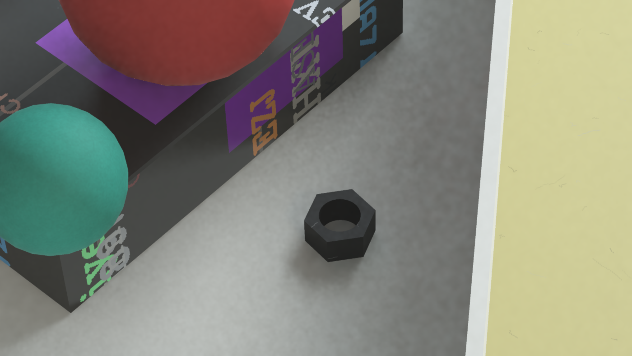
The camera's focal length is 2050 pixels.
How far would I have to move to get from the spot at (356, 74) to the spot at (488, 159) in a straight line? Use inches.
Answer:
5 in or so.
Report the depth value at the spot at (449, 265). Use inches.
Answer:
The spot at (449, 265) sits about 24.6 in away.
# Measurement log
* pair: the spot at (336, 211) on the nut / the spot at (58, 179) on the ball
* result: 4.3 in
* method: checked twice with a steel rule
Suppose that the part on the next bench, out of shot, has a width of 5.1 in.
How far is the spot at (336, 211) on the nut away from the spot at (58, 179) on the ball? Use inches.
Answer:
I get 4.3 in.
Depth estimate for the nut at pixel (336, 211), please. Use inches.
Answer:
The camera is 24.7 in from the nut at pixel (336, 211).
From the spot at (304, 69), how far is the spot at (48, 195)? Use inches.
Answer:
I get 4.8 in.
